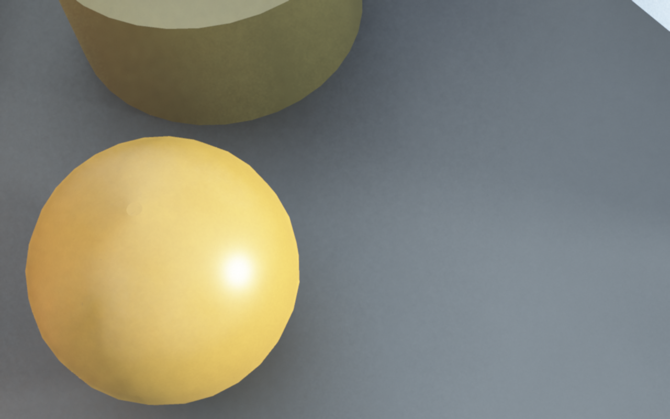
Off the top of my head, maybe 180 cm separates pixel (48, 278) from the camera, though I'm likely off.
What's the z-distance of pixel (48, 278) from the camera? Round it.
Approx. 19 cm

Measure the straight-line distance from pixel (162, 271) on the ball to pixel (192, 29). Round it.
Approx. 8 cm

